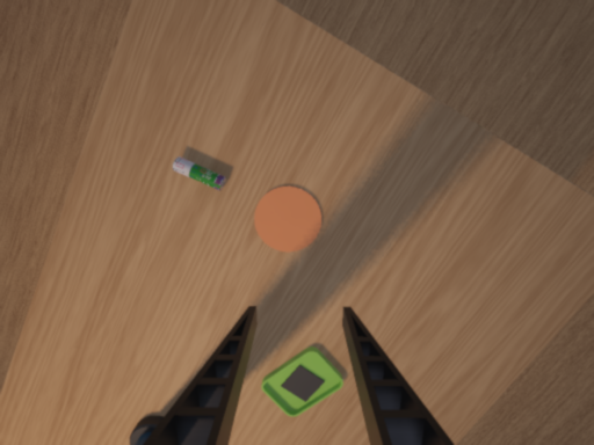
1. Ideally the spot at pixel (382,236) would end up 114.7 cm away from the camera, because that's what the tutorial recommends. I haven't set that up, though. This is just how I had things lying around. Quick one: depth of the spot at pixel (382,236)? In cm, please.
40.9 centimetres
